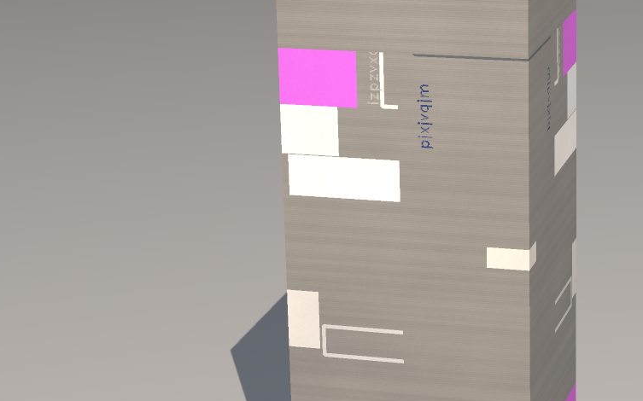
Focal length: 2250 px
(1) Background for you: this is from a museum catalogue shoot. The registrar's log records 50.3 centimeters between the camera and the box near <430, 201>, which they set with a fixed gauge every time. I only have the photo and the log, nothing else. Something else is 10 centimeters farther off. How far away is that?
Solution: Going by the figure you gave, it's 60.3 centimeters.
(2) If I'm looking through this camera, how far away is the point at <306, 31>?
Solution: That's 50 centimeters.
